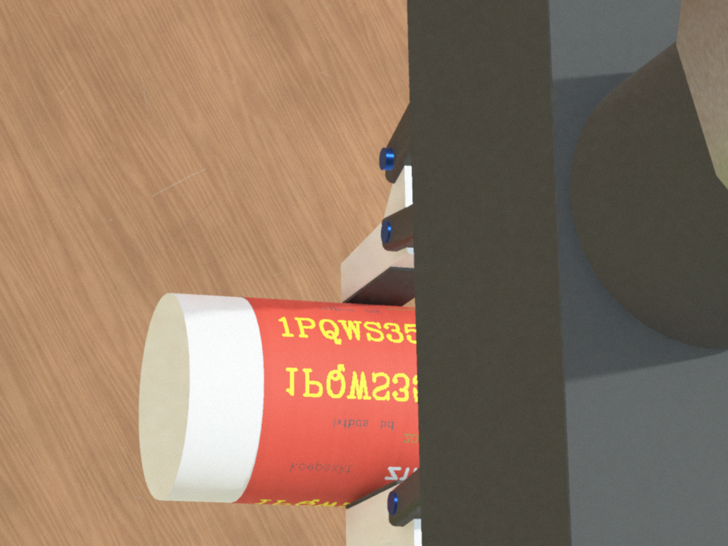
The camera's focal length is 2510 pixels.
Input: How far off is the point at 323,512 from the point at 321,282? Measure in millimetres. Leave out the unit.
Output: 137
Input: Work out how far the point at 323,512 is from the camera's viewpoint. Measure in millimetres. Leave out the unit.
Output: 1494
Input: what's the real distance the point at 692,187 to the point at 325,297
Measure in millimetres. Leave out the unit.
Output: 1158
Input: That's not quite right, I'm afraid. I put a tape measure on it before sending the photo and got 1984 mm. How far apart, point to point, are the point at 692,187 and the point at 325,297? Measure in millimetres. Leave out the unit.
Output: 1984
